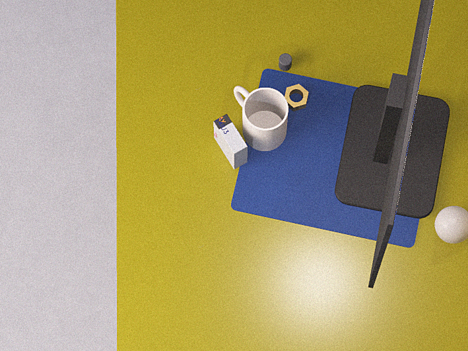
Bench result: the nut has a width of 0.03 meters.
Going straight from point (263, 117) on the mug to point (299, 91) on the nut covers 0.06 meters.
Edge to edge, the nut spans 0.03 meters.
